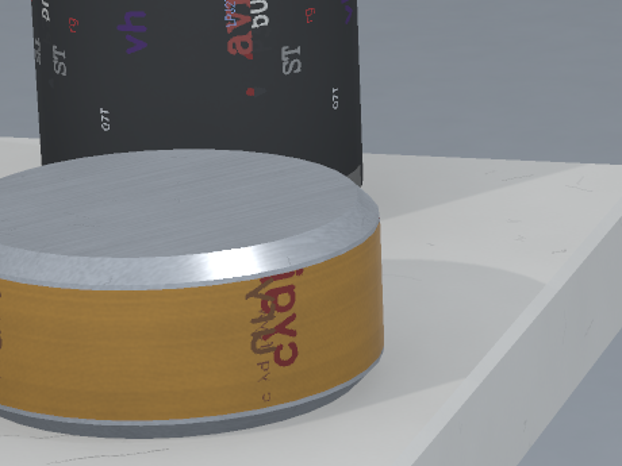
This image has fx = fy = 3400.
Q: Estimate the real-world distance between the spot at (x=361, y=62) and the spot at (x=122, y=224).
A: roughly 3.361 meters
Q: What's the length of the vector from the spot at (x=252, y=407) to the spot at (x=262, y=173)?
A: Looks like 0.063 meters.
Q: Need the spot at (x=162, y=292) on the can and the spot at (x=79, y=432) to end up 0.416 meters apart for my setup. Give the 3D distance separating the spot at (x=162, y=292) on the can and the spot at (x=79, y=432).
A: Straight line: 0.034 meters.
